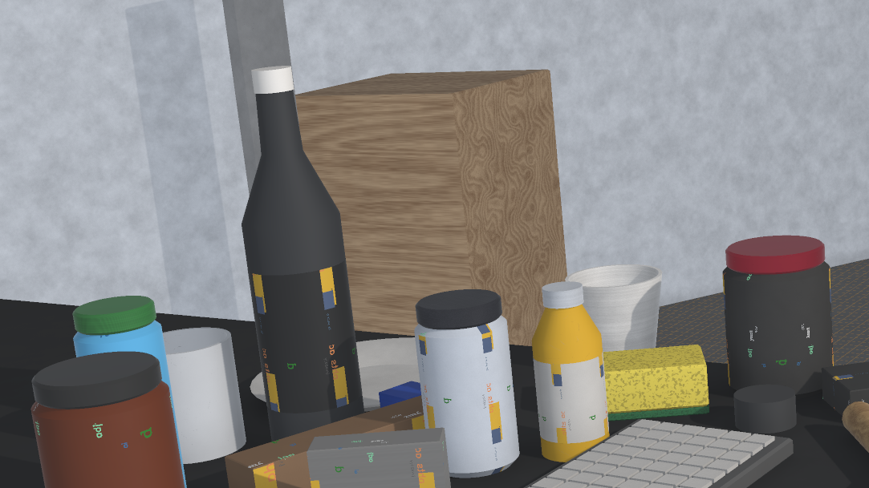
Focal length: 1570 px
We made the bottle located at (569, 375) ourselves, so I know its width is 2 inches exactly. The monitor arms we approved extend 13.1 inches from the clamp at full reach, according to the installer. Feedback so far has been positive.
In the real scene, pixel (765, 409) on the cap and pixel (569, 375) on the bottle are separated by 6 inches, point to point.
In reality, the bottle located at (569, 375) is 2 inches wide.
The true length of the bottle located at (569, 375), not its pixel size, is 5 inches.
